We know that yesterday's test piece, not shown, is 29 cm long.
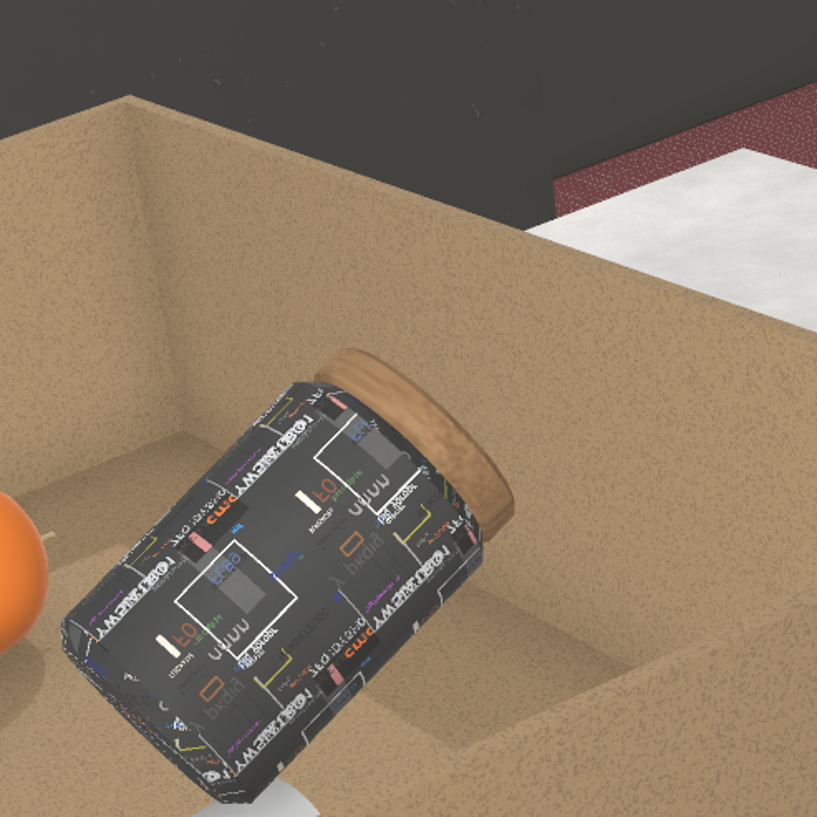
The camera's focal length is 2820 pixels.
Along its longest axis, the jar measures 13.6 cm.
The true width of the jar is 8.1 cm.
